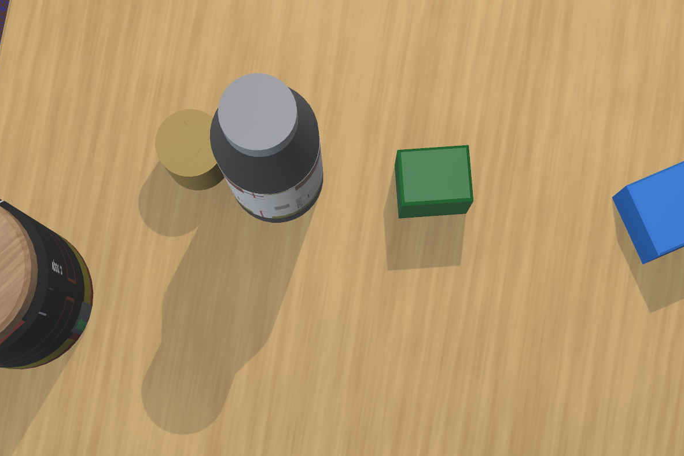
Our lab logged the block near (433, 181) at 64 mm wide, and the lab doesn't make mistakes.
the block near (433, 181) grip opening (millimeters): 64
